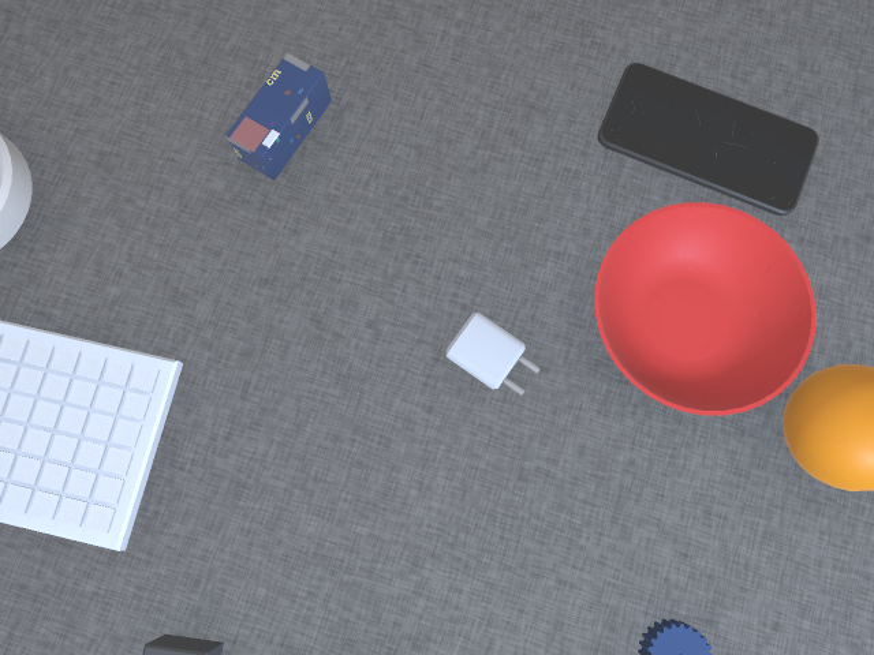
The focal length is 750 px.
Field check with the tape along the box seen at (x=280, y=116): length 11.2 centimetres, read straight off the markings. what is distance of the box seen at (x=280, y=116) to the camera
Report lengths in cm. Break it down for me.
True size ≈ 11.2 cm (given)
Endpoints: (246, 163), (315, 67)
Size in the image = √((315 - 246)² + (163 - 67)²) = 118 px
Depth = focal length × true size / size in the image = 750 × 11.2 / 118 = 71.2 cm
